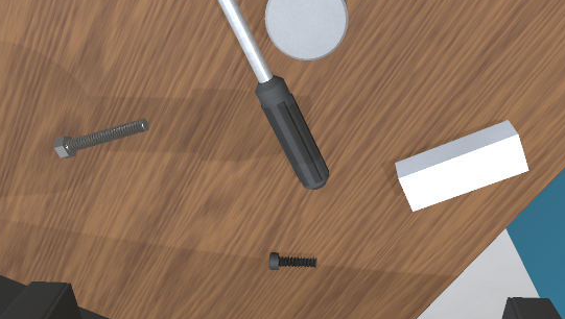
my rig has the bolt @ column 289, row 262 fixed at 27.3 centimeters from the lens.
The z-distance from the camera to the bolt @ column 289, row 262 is 27.3 centimeters.
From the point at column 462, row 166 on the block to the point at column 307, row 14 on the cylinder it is 9.6 centimeters.
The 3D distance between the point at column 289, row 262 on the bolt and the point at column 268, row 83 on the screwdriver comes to 10.1 centimeters.
